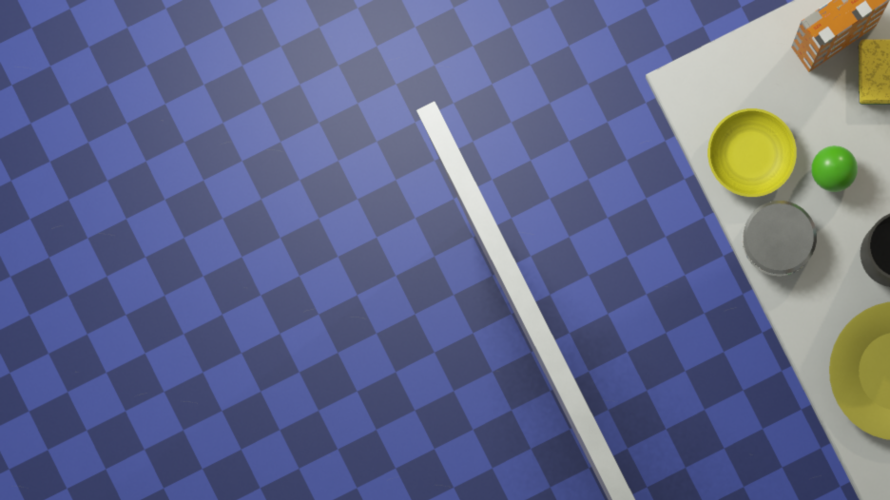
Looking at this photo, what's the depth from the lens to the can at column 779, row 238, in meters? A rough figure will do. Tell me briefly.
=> About 3.5 metres from the camera.
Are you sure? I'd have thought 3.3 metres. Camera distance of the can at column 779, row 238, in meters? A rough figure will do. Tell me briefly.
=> The can at column 779, row 238 sits about 3.5 metres away.
